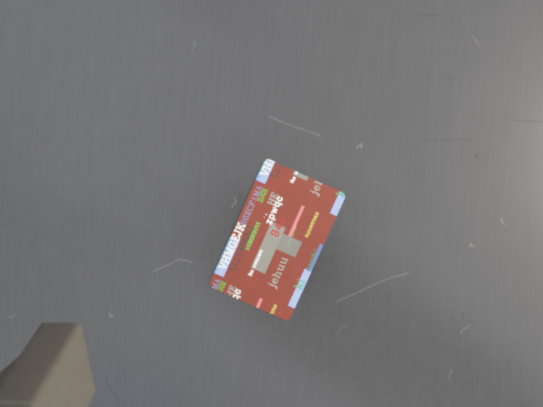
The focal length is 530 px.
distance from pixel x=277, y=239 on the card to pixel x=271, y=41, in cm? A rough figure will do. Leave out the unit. 12
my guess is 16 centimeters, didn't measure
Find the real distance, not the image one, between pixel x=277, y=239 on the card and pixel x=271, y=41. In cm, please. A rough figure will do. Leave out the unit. 12
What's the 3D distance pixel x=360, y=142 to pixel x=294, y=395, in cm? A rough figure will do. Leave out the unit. 16
